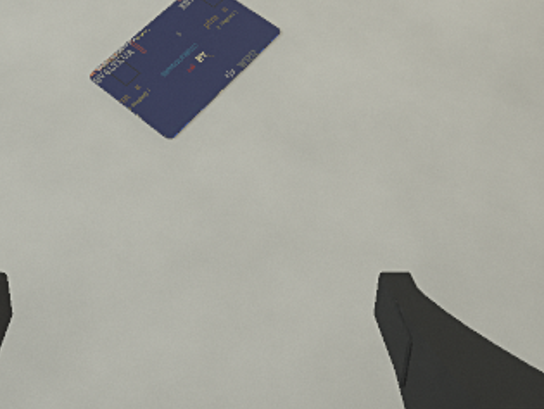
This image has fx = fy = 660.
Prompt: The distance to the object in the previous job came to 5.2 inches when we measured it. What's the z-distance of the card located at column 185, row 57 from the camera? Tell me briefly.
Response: 12.5 inches, roughly.

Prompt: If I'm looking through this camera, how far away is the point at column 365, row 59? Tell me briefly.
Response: 13 inches, roughly.

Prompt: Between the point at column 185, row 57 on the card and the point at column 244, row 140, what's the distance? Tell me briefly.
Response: Approximately 2.1 inches.

